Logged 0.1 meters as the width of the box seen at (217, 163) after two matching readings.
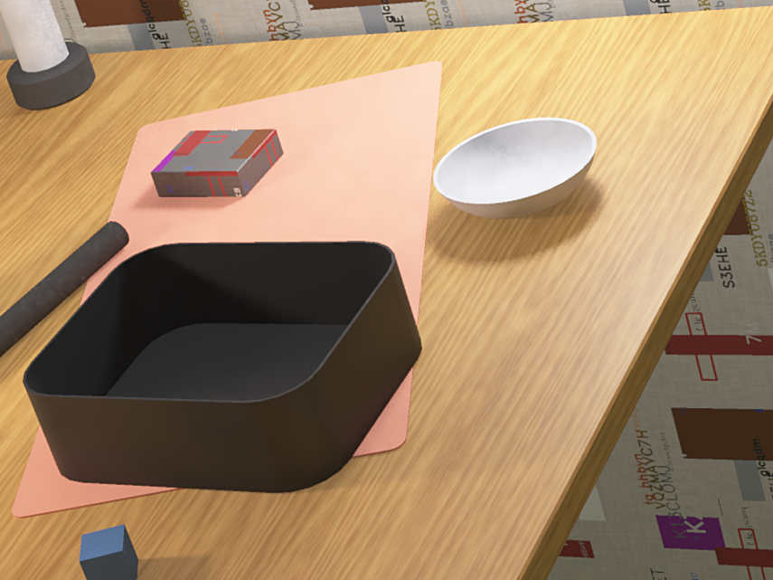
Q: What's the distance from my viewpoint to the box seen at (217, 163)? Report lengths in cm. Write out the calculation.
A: Actual size = 10.0 cm (your figure)
Edge pixels: (157, 164), (275, 162)
Size in pixels = √((275 - 157)² + (164 - 162)²) = 118 px
Focal length ≈ 2350 px
Depth = focal length × actual size / size in pixels = 2350 × 10.0 / 118 = 199.2 cm
